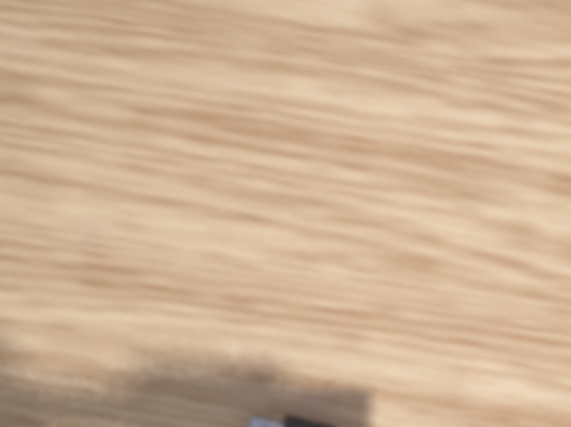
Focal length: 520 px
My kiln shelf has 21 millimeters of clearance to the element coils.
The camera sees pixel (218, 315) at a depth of 178 millimeters.
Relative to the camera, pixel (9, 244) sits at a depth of 176 millimeters.
